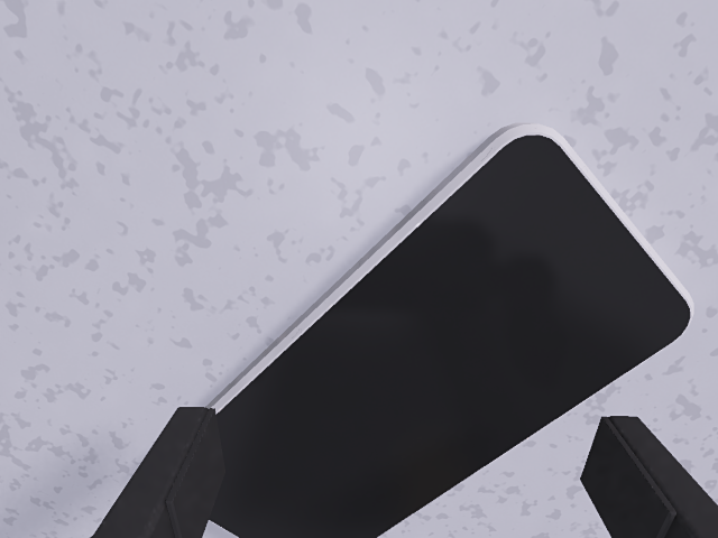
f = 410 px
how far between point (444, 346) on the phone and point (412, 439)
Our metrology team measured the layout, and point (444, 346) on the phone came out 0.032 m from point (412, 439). 0.032 m.
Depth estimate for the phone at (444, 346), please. Approximately 0.104 m.
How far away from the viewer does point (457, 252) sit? Approximately 0.094 m.
